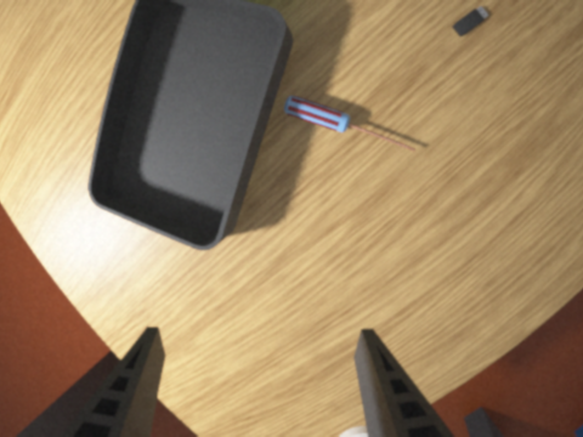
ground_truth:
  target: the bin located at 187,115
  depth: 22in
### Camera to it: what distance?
22in

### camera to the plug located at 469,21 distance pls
18in

